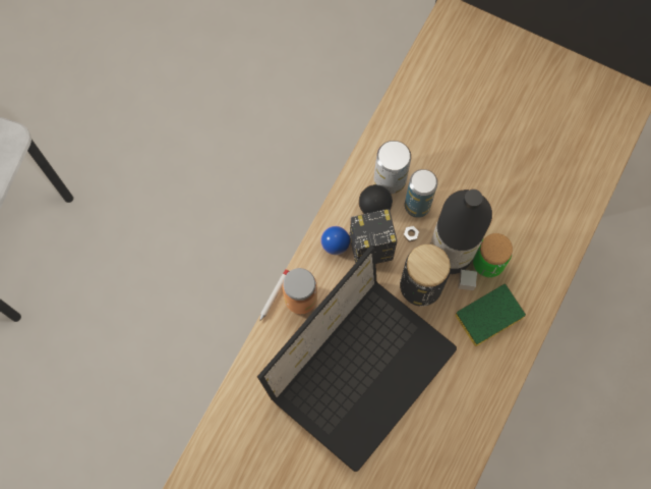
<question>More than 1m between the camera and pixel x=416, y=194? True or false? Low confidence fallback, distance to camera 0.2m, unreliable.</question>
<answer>true</answer>
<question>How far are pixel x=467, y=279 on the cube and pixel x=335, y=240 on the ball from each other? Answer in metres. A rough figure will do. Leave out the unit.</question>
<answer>0.3</answer>
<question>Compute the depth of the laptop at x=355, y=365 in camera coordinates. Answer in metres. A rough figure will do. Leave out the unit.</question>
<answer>1.8</answer>
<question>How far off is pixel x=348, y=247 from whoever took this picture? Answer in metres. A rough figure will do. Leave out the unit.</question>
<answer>1.9</answer>
